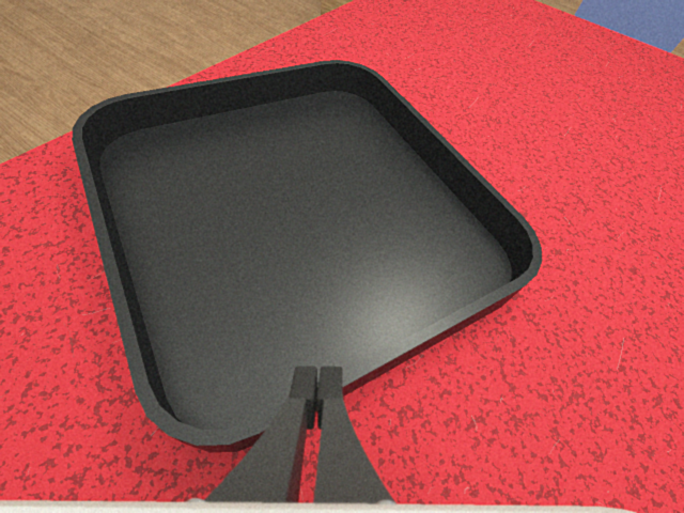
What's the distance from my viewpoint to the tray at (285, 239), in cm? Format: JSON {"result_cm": 27.3}
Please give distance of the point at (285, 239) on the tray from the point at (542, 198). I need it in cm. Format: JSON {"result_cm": 24.7}
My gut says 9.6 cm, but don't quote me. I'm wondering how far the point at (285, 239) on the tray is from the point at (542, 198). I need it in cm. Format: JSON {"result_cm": 24.7}
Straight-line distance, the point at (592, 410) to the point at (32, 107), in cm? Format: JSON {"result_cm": 190}
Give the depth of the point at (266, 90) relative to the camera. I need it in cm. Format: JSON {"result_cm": 35.3}
